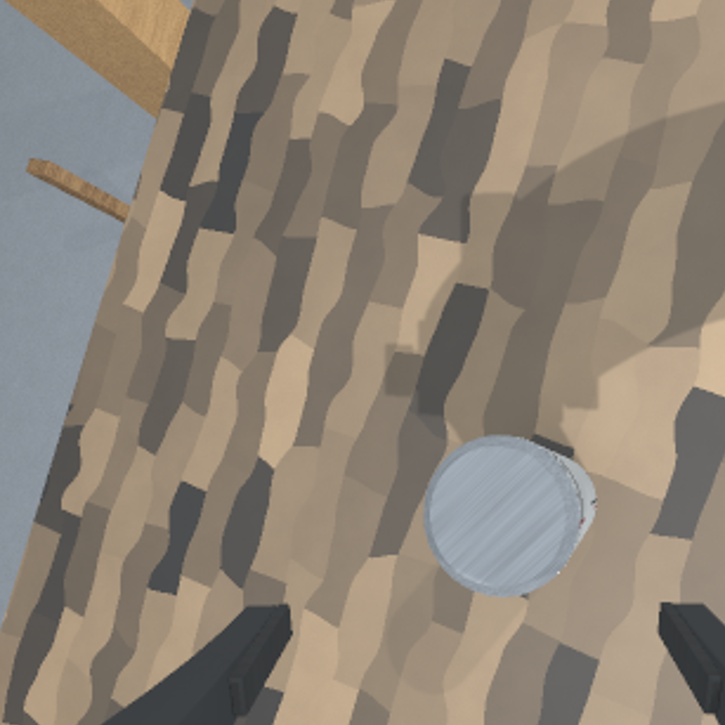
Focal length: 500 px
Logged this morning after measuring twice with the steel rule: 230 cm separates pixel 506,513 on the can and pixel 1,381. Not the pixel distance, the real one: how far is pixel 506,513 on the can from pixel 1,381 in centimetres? 230
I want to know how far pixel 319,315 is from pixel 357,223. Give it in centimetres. 7.8
